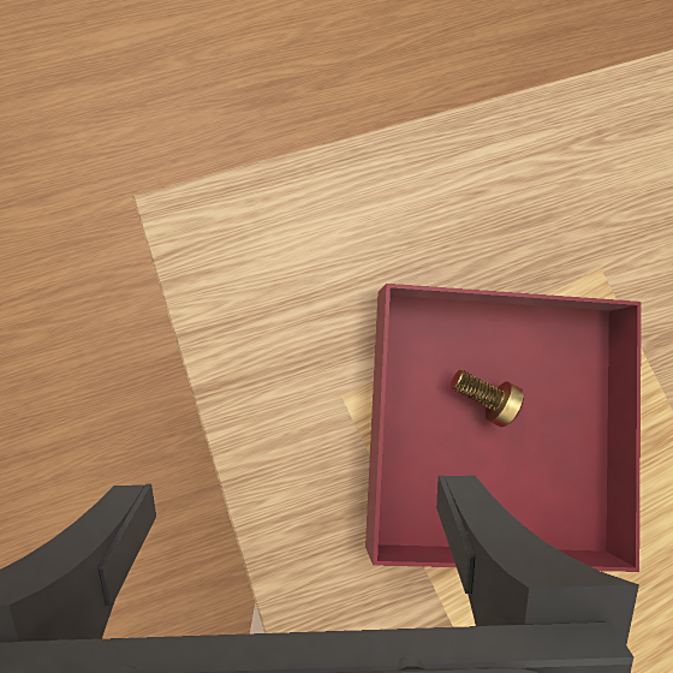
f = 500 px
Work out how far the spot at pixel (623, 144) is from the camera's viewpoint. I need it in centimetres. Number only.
48.3
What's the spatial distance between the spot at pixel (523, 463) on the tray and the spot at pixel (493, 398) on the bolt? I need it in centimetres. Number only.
7.6
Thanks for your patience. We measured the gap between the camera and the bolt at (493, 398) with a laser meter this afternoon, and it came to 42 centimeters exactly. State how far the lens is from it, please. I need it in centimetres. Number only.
42
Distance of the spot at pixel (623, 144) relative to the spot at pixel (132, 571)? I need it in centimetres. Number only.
130.2
